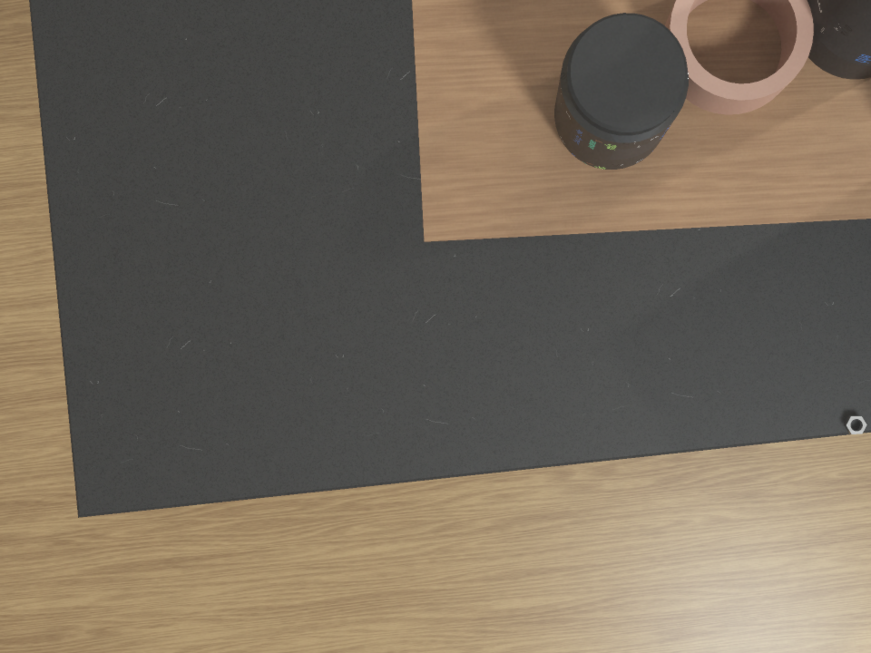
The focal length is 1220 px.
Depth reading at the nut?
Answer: 87.3 cm
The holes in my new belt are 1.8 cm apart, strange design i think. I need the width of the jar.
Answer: 7.8 cm
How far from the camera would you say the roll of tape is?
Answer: 83.7 cm
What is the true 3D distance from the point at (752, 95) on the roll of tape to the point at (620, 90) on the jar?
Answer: 12.9 cm
